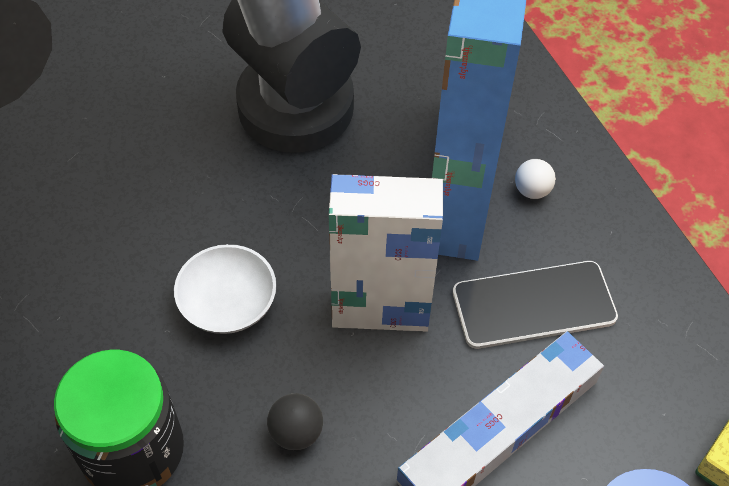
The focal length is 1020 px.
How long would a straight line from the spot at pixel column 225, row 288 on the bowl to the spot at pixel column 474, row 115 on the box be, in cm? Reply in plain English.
Straight-line distance, the spot at pixel column 225, row 288 on the bowl to the spot at pixel column 474, row 115 on the box: 30.2 centimetres.
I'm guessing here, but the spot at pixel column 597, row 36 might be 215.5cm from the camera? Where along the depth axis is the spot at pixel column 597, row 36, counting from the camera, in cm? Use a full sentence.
Seen from the camera, the spot at pixel column 597, row 36 lies at a depth of 233.7 centimetres.
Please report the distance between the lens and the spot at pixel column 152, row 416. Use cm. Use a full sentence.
The distance from the camera to the spot at pixel column 152, row 416 is 78.1 centimetres.
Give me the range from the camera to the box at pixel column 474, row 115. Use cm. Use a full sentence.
Seen from the camera, the box at pixel column 474, row 115 lies at a depth of 81.6 centimetres.
